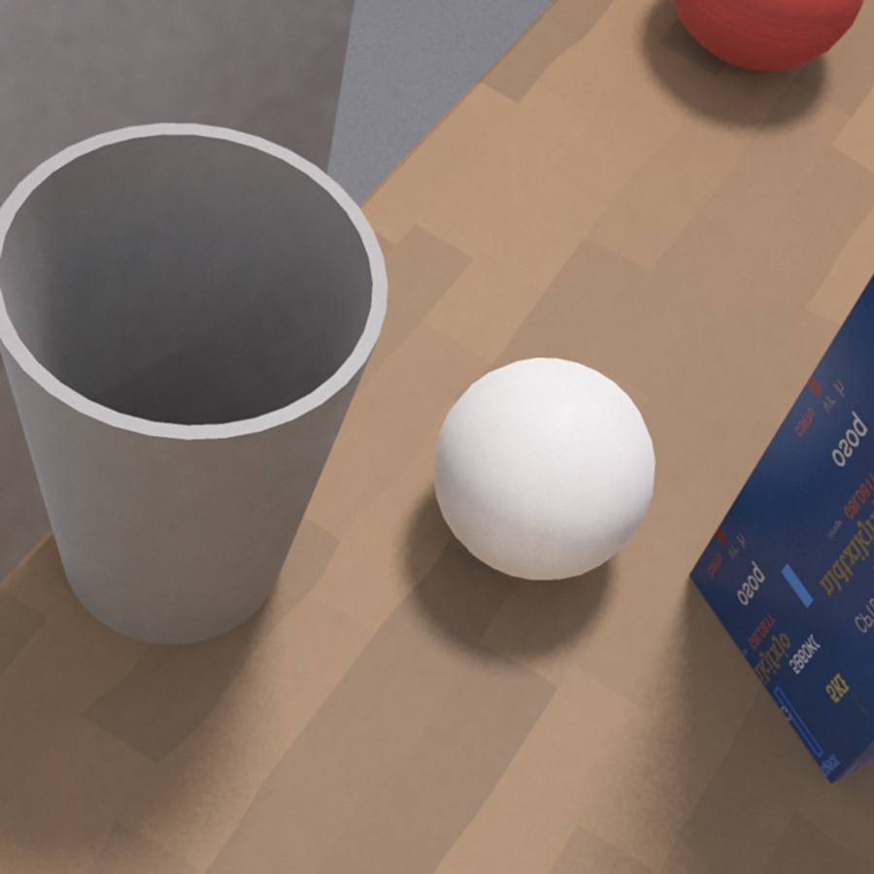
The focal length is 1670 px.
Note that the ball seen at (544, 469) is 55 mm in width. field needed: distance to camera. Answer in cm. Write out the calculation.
Physical size ≈ 5.5 cm (from the question)
Opposite edges: (433, 469), (654, 469)
Apparent size = 654 − 433 = 221 px
Depth = focal length × physical size ÷ apparent size = 1670 × 5.5 ÷ 221 = 41.6 cm
